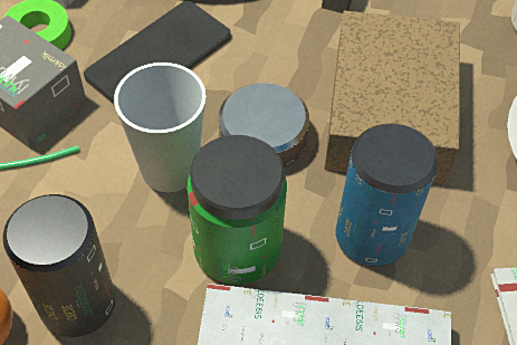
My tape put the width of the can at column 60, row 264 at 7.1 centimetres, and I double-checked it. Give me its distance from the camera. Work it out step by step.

True size: about 7.1 cm (as stated)
Opposite edges: (24, 284), (101, 246)
Size in the image = sqrt((101 - 24)^2 + (284 - 246)^2) = 86 px
Focal length: about 780 px
Depth = focal length * true size / size in the image = 780 * 7.1 / 86 = 64.4 cm
